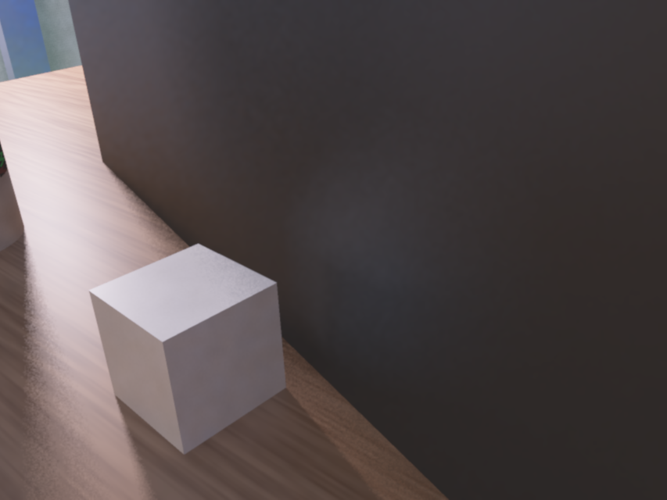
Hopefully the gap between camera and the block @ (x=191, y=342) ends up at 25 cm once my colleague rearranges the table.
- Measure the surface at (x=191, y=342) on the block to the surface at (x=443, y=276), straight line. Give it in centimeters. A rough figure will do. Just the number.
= 9
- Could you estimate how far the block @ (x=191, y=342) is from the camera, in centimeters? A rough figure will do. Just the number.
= 22
